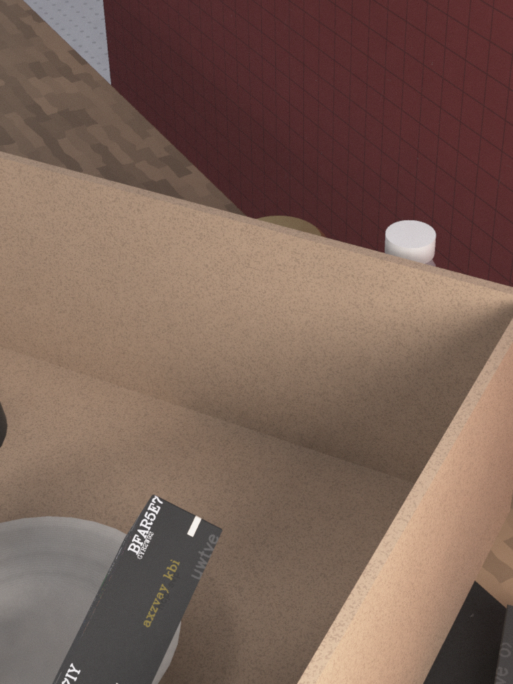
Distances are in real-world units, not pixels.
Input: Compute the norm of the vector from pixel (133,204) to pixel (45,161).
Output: 38.2 cm
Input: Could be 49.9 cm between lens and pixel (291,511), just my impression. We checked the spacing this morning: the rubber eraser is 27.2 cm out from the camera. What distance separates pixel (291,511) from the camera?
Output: 85.1 cm
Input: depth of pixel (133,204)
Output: 84.3 cm
